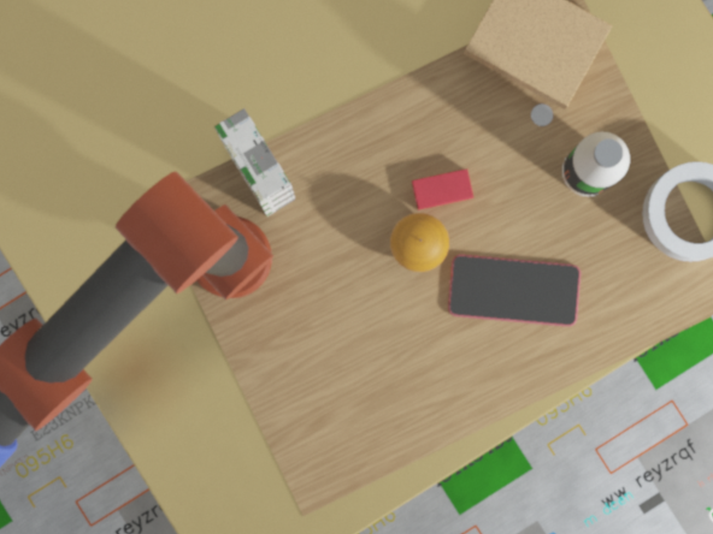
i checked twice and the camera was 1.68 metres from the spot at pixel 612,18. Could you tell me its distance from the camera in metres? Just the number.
1.68
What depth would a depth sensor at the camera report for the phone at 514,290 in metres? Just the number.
1.66
